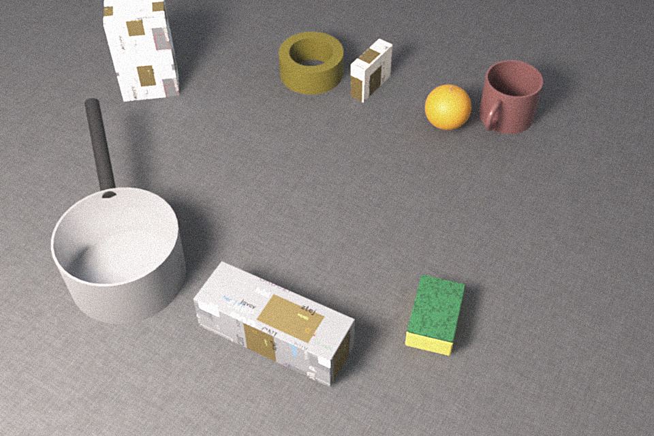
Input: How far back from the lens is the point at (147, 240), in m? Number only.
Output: 1.226
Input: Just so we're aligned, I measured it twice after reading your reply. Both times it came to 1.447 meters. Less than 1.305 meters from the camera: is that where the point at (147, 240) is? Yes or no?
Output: no
